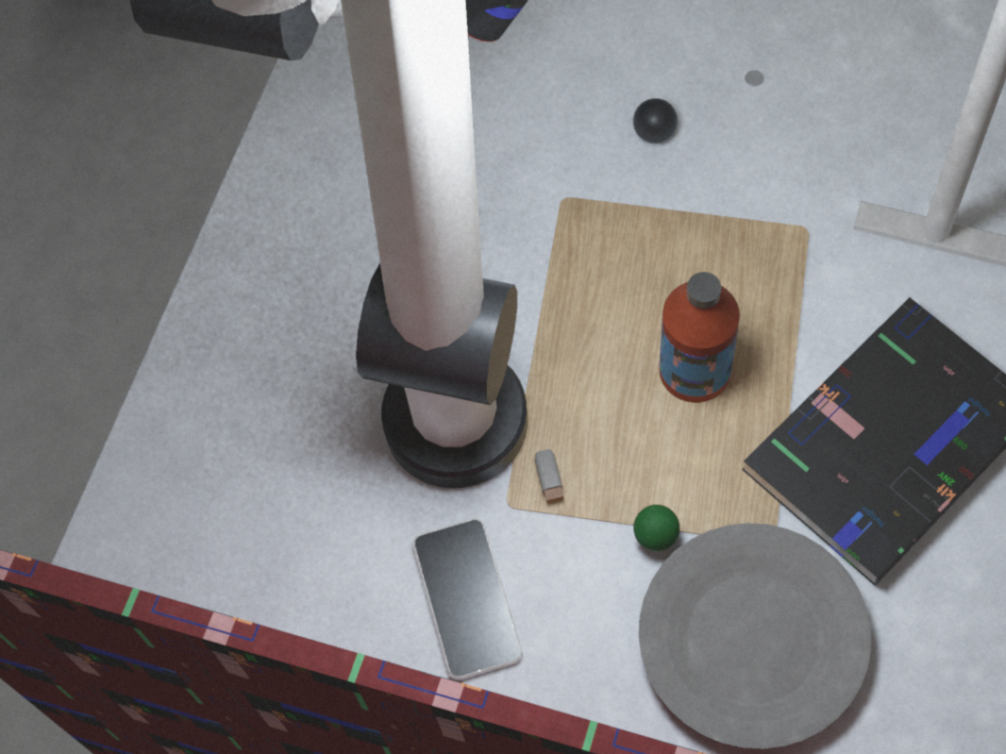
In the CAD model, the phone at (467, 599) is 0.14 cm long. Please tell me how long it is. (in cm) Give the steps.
0.14 cm can't be right, so I'll go by the picture.
Distance from the camera: about 154.7 cm
Opposite edges: (446, 527), (488, 671)
Span in pixels = sqrt((488 - 446)^2 + (671 - 527)^2) = 150 px
Focal length: about 1700 px
True span = distance from the camera * span in pixels / focal length = 154.7 * 150 / 1700 = 13.7 cm
